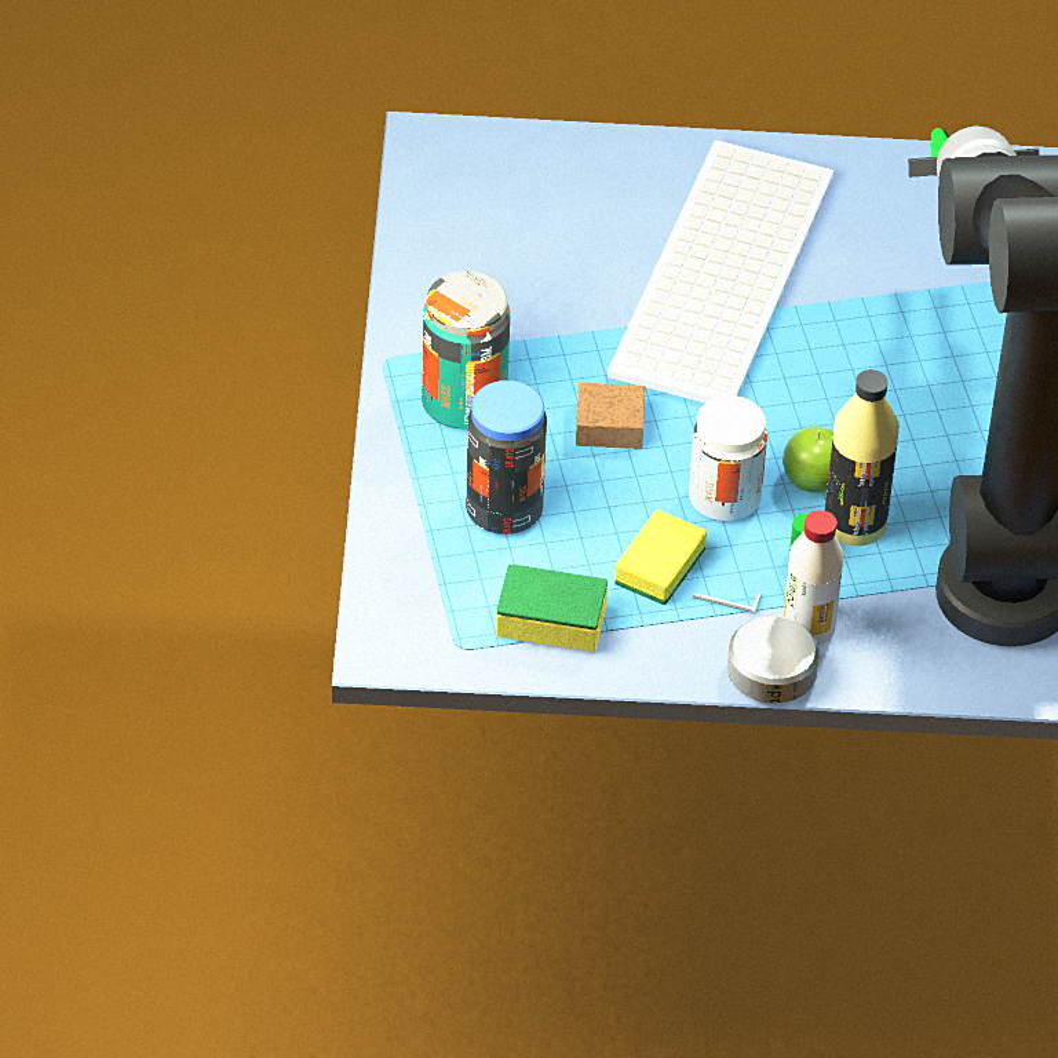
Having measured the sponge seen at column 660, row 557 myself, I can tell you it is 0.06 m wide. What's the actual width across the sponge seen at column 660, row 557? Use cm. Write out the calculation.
Real size: about 6.0 cm (your figure)
There's nothing to calculate: the width is 6.0 cm.
